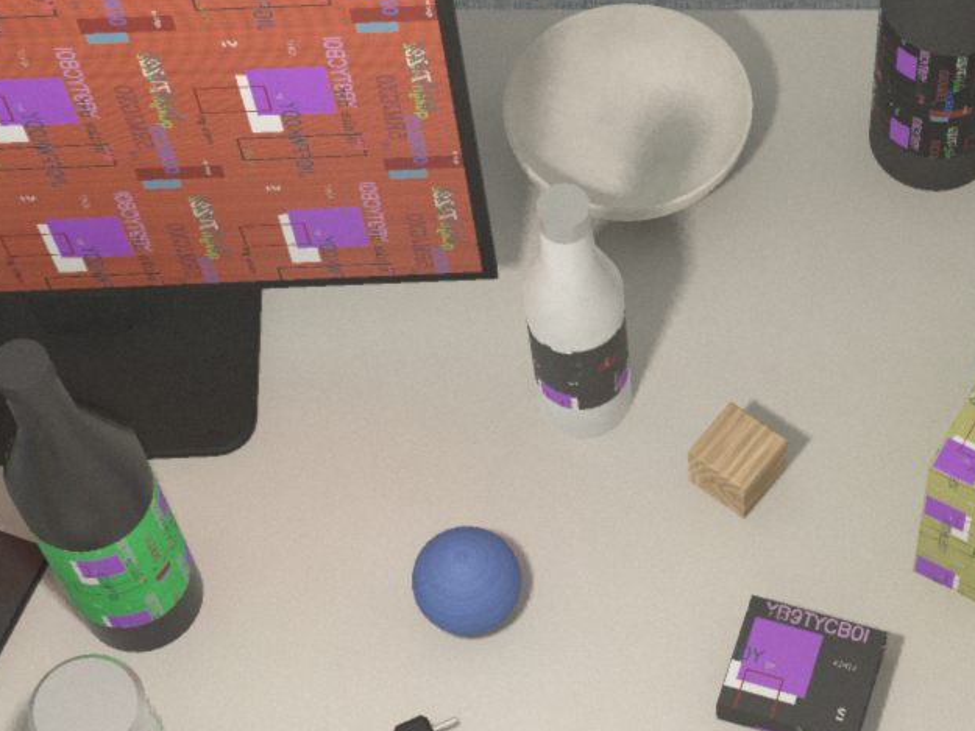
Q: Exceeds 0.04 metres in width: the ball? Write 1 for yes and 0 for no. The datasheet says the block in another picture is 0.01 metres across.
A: 1.
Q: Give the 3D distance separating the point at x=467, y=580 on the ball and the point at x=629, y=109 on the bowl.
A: Approximately 0.39 metres.
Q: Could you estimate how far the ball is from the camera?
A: Approximately 1.51 metres.
